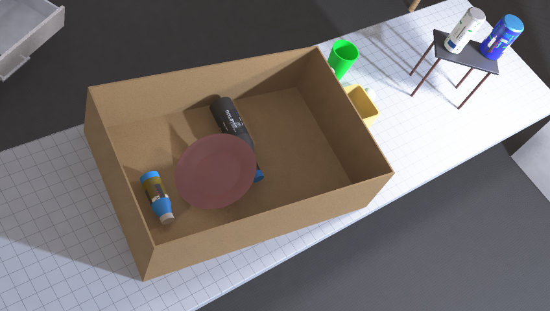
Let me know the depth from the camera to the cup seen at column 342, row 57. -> 1.85 m
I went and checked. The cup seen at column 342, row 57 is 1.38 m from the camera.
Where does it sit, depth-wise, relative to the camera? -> 1.38 m
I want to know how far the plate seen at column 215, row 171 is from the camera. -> 1.14 m
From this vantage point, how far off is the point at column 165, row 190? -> 1.1 m
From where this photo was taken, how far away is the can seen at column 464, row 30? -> 1.28 m
